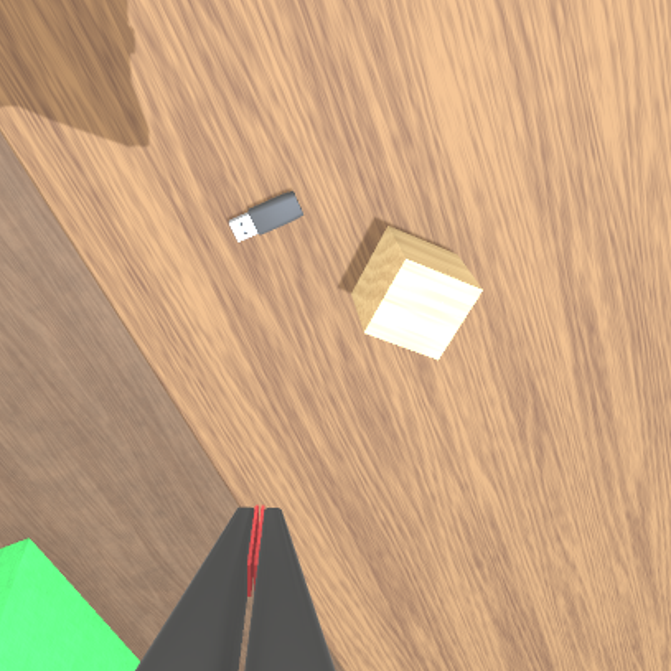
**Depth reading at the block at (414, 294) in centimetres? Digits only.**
33.9

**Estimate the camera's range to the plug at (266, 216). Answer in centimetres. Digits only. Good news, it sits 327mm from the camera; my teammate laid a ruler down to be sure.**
32.7

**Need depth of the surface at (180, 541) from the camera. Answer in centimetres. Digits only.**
161

